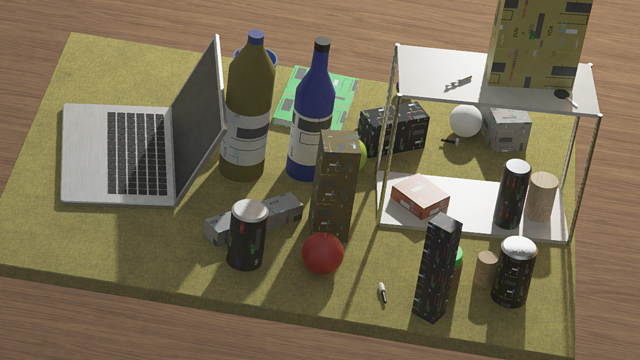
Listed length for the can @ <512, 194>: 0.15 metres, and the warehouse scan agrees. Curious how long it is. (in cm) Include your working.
Real span ~ 15.0 cm (from the question)
Answer: 15.0 cm
